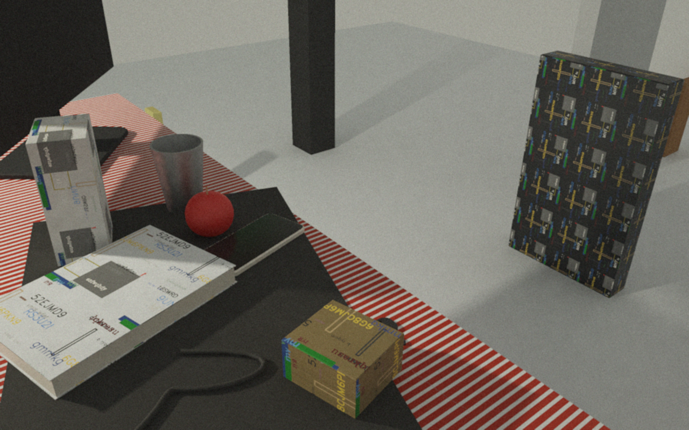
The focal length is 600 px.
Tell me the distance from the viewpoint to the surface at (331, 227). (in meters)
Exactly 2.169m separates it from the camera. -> 2.169
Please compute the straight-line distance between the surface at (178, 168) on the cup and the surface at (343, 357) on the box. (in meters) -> 0.339
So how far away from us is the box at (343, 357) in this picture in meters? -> 0.442
